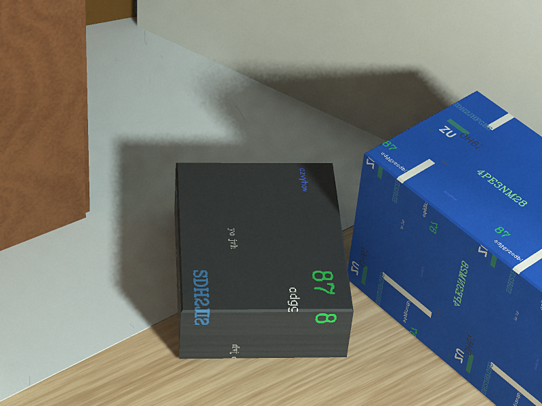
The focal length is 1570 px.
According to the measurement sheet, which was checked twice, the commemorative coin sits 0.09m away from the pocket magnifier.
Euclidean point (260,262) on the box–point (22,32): 0.14m
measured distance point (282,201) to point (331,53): 0.1m
